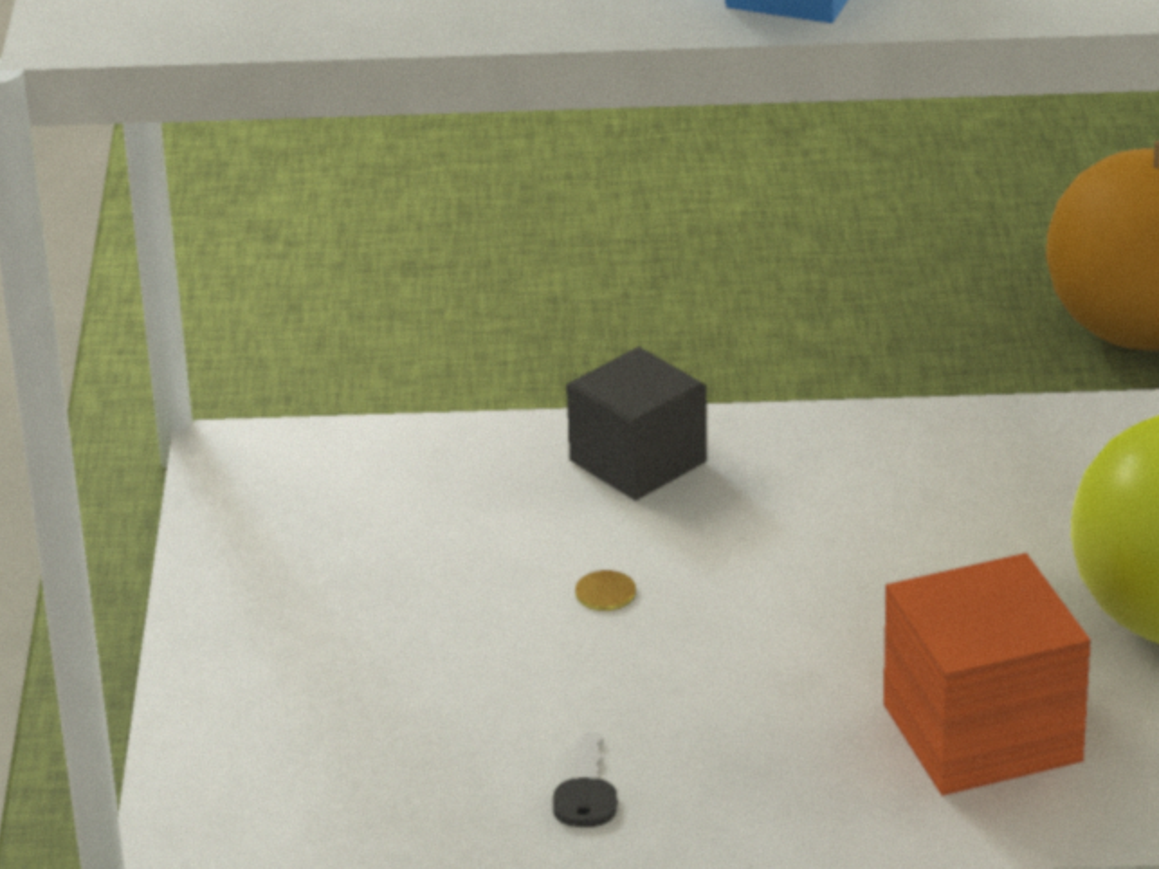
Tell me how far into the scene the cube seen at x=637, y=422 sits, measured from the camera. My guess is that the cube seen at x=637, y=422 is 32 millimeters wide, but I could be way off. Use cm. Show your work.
Actual size ≈ 5.5 cm
Endpoints: (569, 459), (706, 386)
Size in the image = √((706 - 569)² + (459 - 386)²) = 155 px
Focal length ≈ 3640 px
Depth = focal length × actual size / size in the image = 3640 × 5.5 / 155 = 129.2 cm
